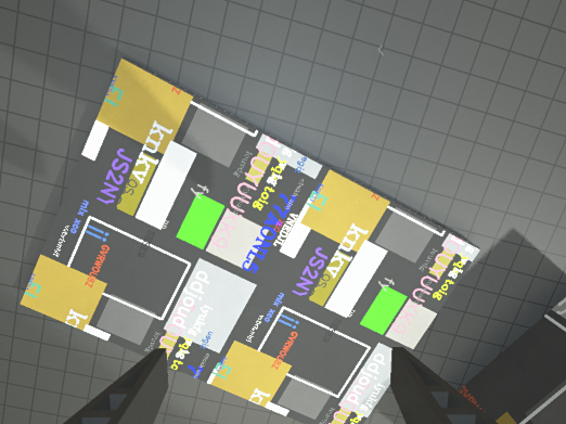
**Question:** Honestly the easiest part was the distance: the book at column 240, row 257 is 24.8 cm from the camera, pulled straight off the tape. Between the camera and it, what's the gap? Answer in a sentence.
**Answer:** The distance between the lens and the book at column 240, row 257 is 24.8 cm.

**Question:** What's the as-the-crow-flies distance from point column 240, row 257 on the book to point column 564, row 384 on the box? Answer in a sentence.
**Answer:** The direct distance between point column 240, row 257 on the book and point column 564, row 384 on the box works out to 22.3 cm.

